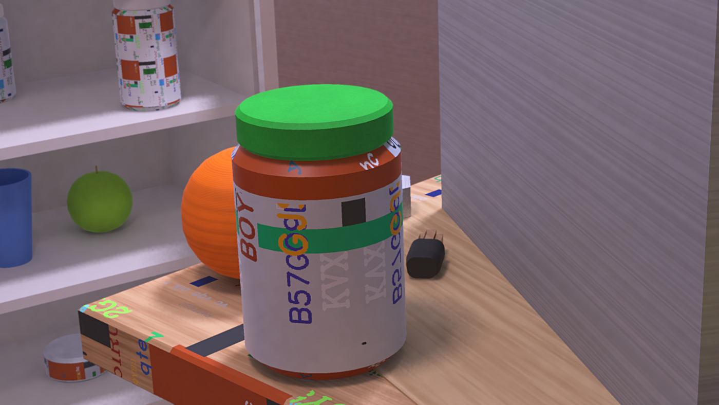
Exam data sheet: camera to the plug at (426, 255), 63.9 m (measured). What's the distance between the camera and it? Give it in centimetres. It looks closer to 63.9 cm, so I'd double-check that 63.9 m.
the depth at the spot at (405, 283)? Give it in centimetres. Looks like 63.8 cm.
